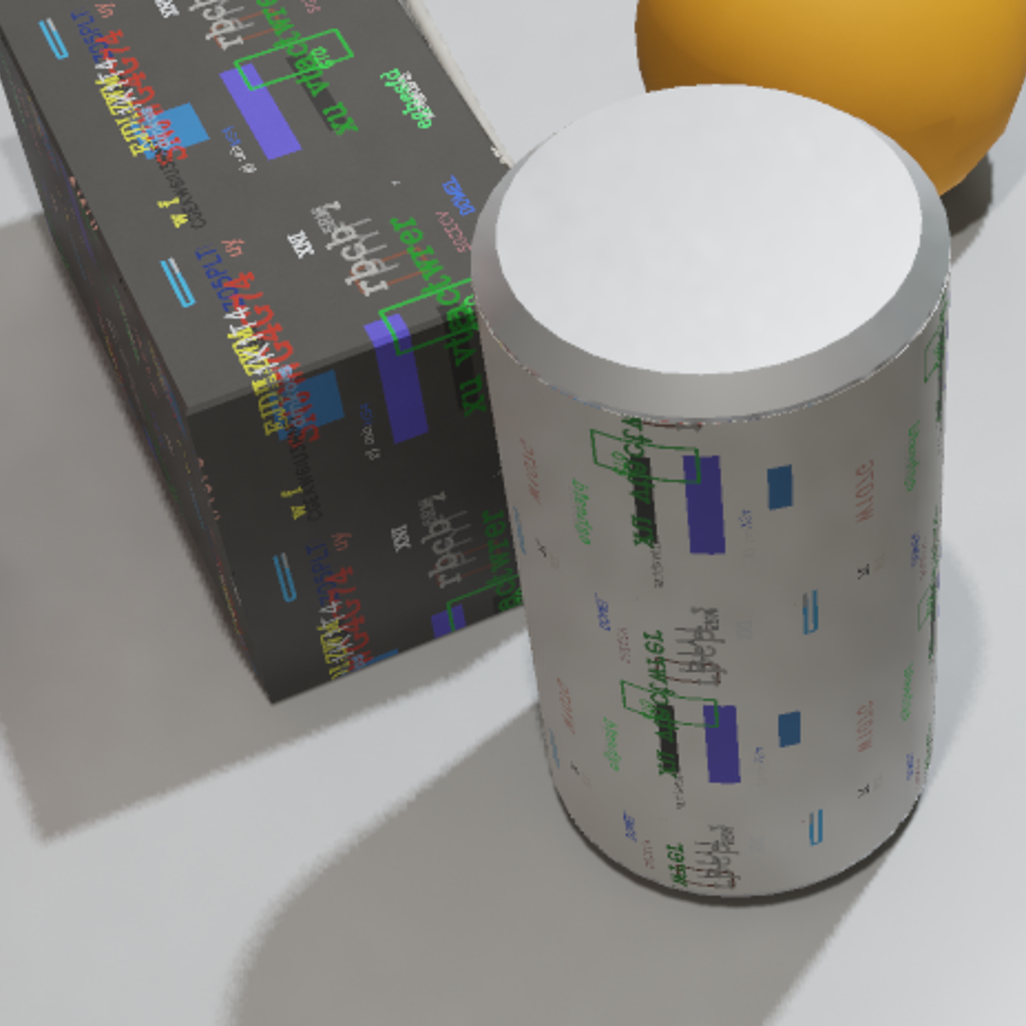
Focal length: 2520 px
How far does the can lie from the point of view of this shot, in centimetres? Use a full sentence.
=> Relative to the camera, the can sits at a depth of 33.3 centimetres.
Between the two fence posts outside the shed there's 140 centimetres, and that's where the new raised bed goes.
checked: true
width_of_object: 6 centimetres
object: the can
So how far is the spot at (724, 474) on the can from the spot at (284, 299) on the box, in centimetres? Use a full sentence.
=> Measured in 3D, the distance from the spot at (724, 474) on the can to the spot at (284, 299) on the box is 10 centimetres.
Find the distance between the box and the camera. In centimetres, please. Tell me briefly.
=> The camera depth at the box is 38.8 centimetres.
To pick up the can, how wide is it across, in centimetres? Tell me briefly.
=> For the can, the width is 6 centimetres.
